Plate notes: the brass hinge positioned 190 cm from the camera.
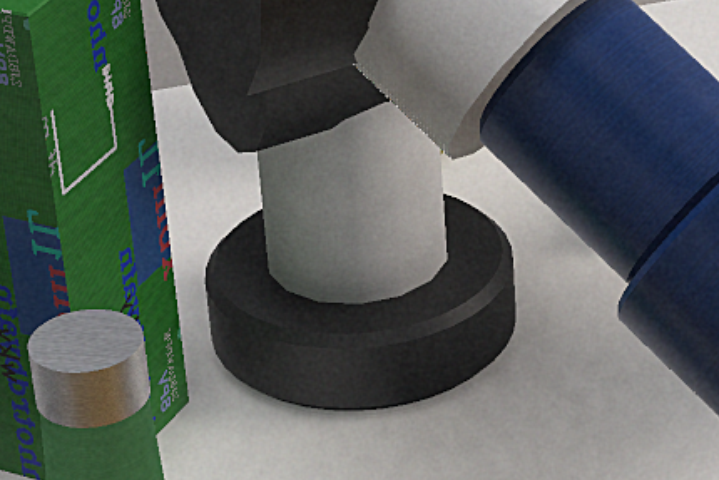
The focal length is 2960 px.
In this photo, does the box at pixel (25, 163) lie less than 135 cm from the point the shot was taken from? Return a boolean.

true

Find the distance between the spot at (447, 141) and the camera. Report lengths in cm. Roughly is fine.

77 cm

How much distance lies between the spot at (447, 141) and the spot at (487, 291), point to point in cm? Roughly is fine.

37 cm

